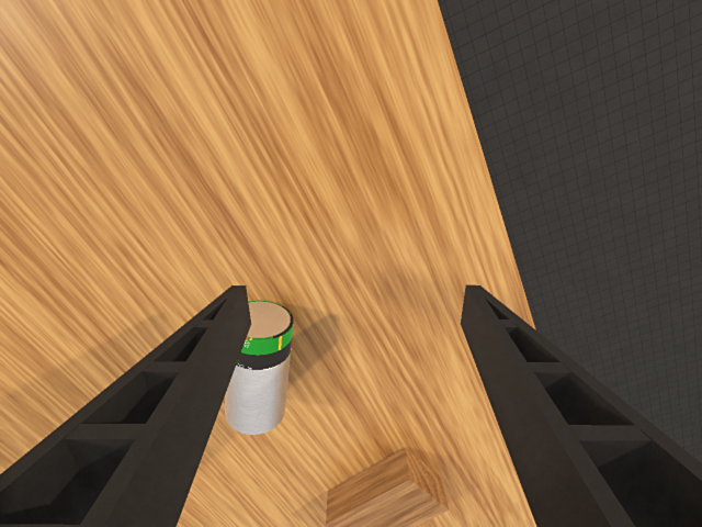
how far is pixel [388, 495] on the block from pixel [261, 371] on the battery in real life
approximately 101 millimetres
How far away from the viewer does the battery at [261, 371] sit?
approximately 145 millimetres
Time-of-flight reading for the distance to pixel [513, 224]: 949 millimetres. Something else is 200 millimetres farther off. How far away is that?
1149 millimetres
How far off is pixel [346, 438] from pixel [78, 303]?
approximately 139 millimetres
